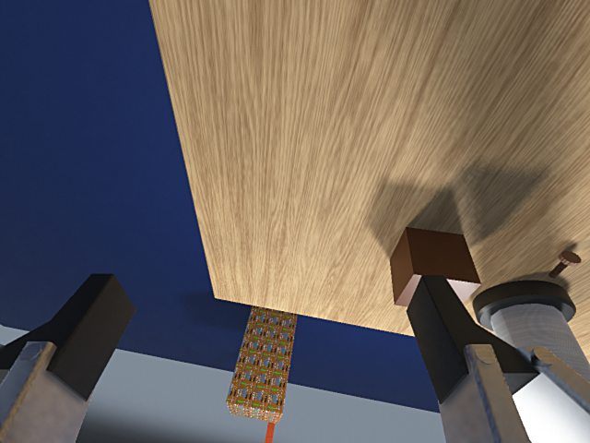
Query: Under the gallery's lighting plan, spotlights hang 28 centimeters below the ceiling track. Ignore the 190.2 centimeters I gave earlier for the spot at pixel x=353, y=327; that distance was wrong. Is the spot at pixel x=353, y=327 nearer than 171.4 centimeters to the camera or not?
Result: No.
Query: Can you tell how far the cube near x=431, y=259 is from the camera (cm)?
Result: ~23.6 centimeters.
